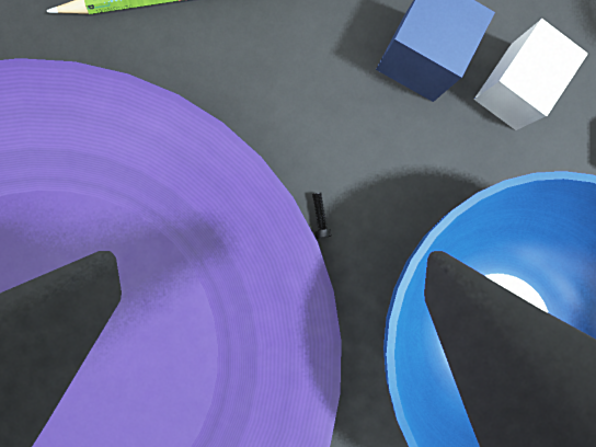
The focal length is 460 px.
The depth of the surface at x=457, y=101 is 235 mm.
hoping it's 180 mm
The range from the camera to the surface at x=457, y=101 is 235 mm.
